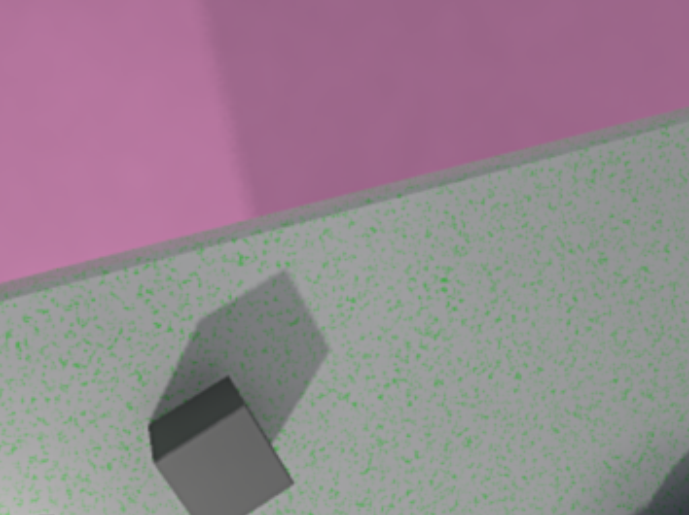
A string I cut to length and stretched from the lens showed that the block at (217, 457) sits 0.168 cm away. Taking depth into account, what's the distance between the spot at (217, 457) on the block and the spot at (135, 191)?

about 0.776 m

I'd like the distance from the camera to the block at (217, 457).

About 0.168 m, going by the photo. Is 0.168 cm a typo?

